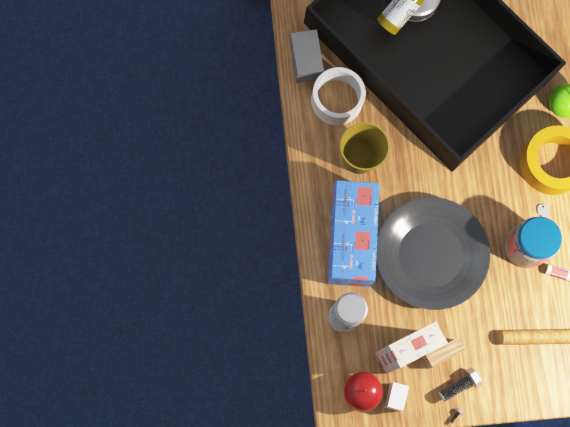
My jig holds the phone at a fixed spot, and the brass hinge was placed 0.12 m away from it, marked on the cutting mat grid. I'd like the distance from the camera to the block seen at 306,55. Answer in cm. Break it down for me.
True size: about 8.7 cm
Edges: (302, 31), (310, 80)
Size in pixels = sqrt((310 - 302)^2 + (80 - 31)^2) = 50 px
Focal length: about 1120 px
Distance = focal length * true size / size in pixels = 1120 * 8.7 / 50 = 194.9 cm
